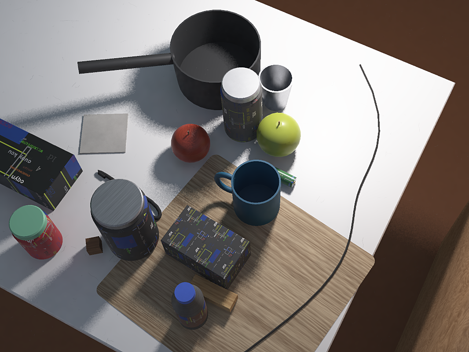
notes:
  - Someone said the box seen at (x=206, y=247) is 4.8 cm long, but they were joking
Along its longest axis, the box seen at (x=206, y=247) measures 13.6 cm.
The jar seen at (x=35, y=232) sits 104.9 cm from the camera.
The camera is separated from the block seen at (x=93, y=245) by 112.4 cm.
